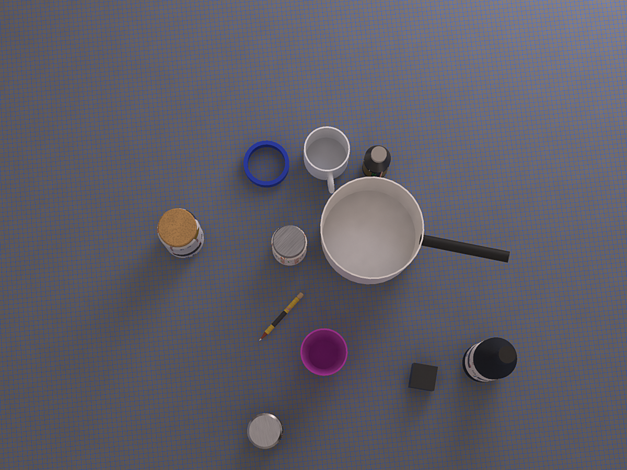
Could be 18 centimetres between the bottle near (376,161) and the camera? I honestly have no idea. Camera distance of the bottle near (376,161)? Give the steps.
Actual size ≈ 5.0 cm
Endpoints: (363, 158), (388, 165)
Apparent size = sqrt((388 - 363)^2 + (165 - 158)^2) = 26 px
Focal length ≈ 1200 px
Depth = focal length * actual size / apparent size = 1200 * 5.0 / 26 = 230.8 cm
